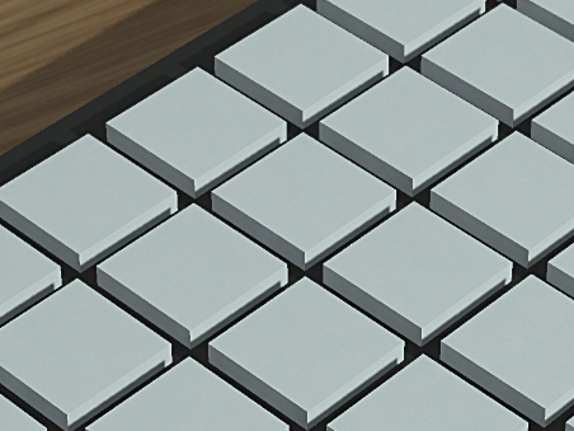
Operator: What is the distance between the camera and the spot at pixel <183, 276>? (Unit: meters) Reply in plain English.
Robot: The spot at pixel <183, 276> sits about 0.327 m away.
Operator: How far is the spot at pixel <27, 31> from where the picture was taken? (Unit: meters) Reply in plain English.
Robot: Maybe 0.391 m.
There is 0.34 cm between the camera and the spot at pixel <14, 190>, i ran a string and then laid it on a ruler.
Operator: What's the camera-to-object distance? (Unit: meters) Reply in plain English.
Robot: About 0.339 m, going by the photo. Is 0.34 cm a typo?
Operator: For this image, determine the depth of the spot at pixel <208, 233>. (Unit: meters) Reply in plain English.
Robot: About 0.333 m.
